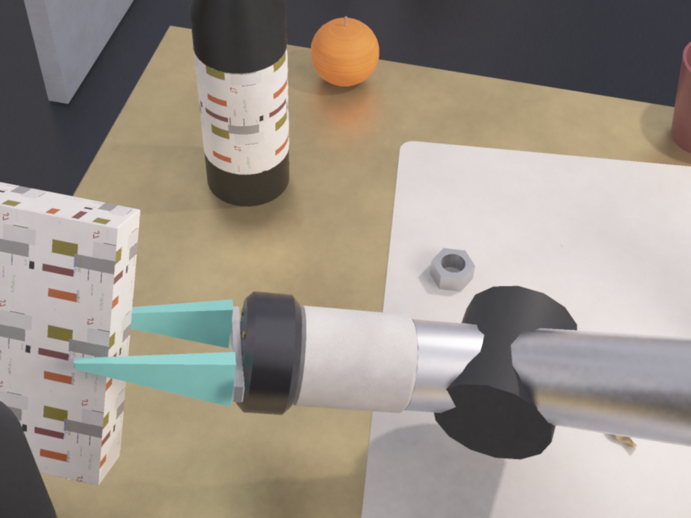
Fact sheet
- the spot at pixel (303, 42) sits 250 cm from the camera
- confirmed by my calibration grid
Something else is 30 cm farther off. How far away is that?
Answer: That would be 280 cm.
